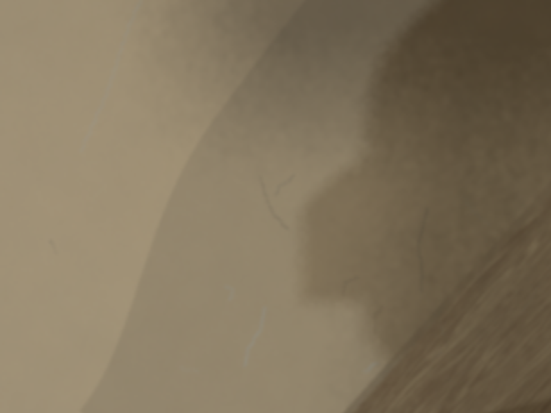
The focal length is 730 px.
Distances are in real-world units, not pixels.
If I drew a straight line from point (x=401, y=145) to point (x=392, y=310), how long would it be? 2.4cm.
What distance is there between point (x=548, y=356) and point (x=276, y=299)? 79.4cm.
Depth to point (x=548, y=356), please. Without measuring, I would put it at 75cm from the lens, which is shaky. 81.9cm.
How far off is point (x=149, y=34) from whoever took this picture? 10.1cm.
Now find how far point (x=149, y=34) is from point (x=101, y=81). 0.9cm.
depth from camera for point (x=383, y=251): 10.5cm.
